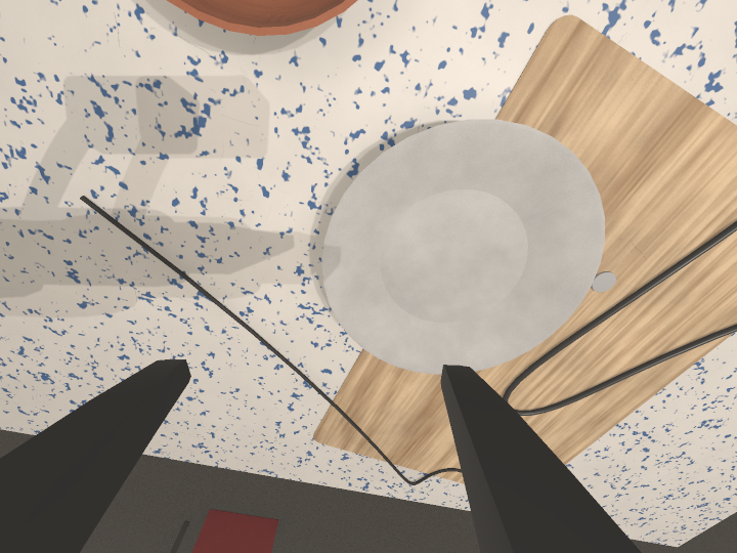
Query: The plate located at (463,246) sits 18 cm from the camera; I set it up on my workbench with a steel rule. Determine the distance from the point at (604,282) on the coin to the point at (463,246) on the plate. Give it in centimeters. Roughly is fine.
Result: 10 cm
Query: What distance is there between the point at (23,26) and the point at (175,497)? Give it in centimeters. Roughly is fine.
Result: 182 cm
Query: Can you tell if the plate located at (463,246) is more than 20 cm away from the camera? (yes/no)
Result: no
